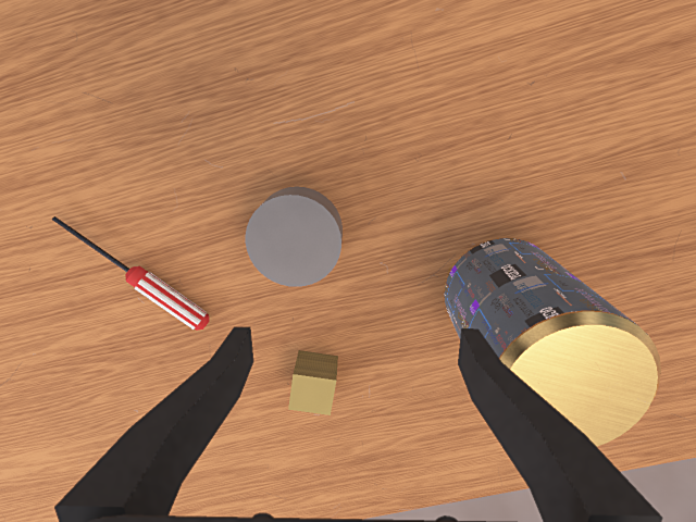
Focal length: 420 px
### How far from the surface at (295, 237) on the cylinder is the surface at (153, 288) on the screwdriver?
10.5 centimeters

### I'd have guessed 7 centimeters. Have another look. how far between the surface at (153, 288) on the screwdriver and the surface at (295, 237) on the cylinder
10.5 centimeters

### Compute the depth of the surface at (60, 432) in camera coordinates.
33.5 centimeters

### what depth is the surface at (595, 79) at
24 centimeters

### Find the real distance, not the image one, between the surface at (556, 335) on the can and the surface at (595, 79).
15.9 centimeters

